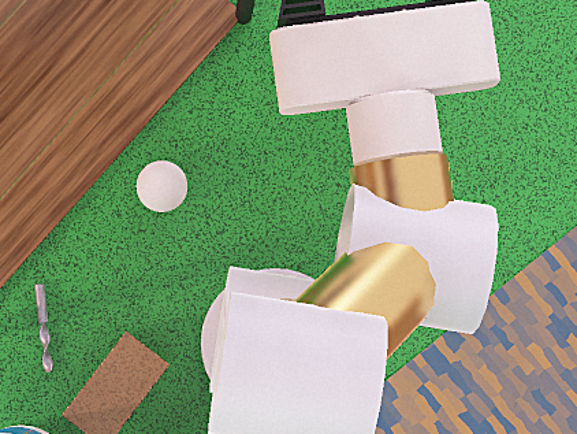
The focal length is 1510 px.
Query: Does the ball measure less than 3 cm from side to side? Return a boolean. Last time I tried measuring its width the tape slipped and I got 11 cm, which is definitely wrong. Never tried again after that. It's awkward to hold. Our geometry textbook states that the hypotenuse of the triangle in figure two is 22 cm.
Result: false
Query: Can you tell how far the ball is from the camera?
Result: roughly 125 cm
